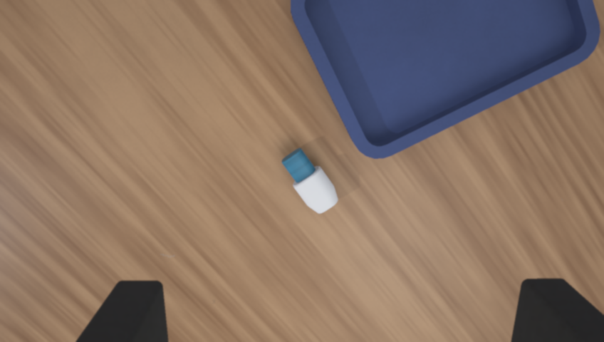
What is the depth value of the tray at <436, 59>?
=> Approx. 0.186 m.
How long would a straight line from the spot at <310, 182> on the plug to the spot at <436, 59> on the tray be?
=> Approx. 0.075 m.
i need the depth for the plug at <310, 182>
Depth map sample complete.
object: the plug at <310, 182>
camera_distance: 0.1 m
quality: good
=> 0.1 m.
